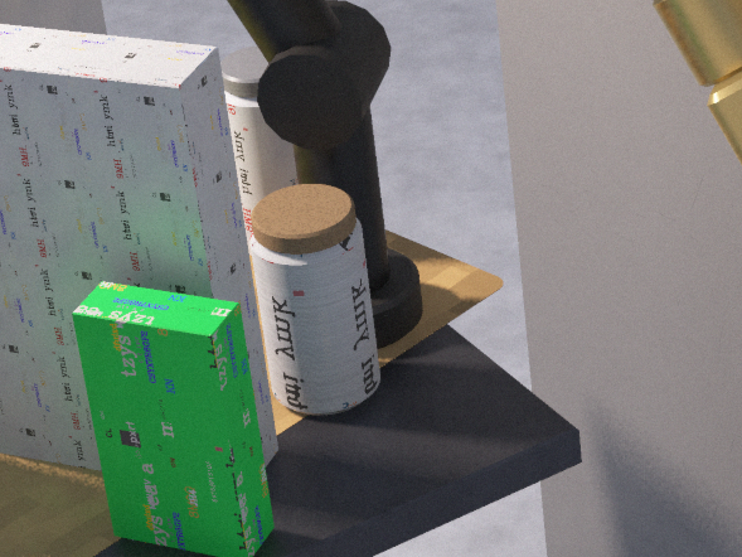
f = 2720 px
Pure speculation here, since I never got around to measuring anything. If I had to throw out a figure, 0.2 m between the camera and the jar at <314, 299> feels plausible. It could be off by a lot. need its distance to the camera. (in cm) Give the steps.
Actual size ≈ 7.2 cm
Edges: (260, 306), (369, 292)
Apparent size = √((369 − 260)² + (306 − 292)²) = 110 px
Distance from the camera = focal length × actual size / apparent size = 2720 × 7.2 / 110 = 178.0 cm
